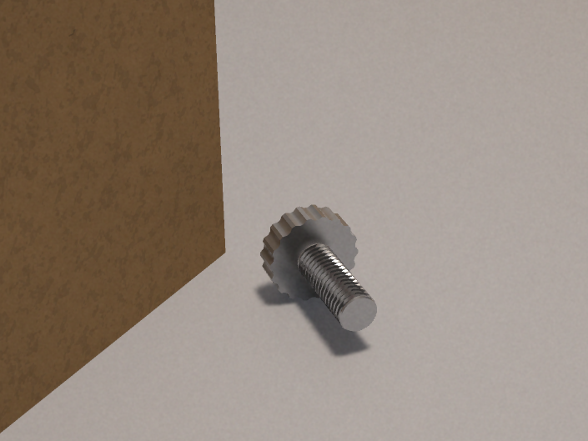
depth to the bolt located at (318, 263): 30 centimetres
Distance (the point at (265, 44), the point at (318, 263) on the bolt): 19 centimetres
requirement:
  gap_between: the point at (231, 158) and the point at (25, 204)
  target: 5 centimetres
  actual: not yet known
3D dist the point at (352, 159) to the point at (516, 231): 6 centimetres
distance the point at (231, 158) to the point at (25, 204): 13 centimetres
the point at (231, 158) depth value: 39 centimetres
